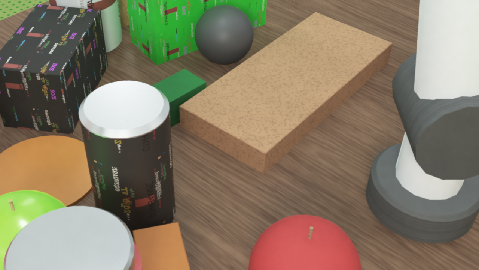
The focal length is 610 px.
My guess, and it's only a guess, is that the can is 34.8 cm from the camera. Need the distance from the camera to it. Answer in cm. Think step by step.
Physical span: about 6.3 cm
Edges: (88, 168), (172, 152)
Apparent span = sqrt((172 - 88)^2 + (168 - 152)^2) = 86 px
Distance from the camera = focal length * physical span / apparent span = 610 * 6.3 / 86 = 44.7 cm
